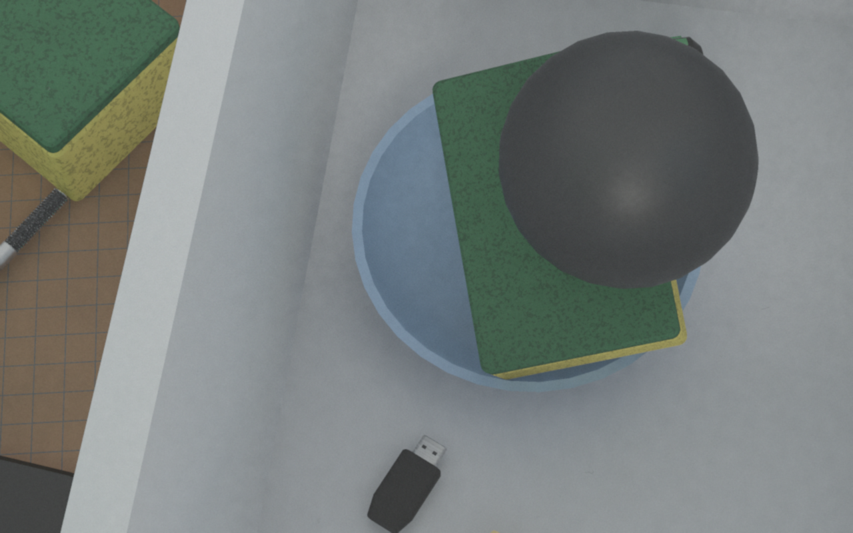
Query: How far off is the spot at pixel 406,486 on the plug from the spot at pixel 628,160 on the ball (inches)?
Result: 5
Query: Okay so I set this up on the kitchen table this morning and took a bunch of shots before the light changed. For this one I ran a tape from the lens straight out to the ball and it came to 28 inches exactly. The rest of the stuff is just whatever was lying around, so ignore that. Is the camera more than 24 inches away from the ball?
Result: Yes
